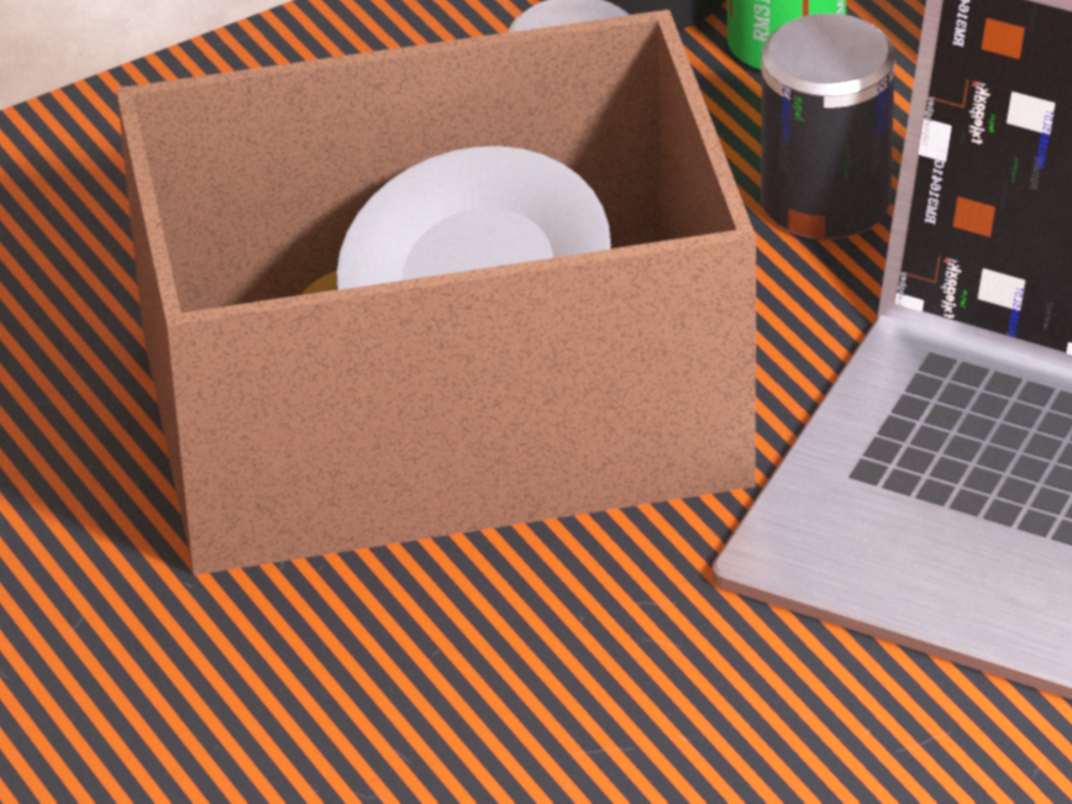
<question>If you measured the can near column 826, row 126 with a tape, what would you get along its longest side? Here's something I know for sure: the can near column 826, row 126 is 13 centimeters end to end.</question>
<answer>13 centimeters</answer>
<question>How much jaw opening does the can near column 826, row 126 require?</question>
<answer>7 centimeters</answer>
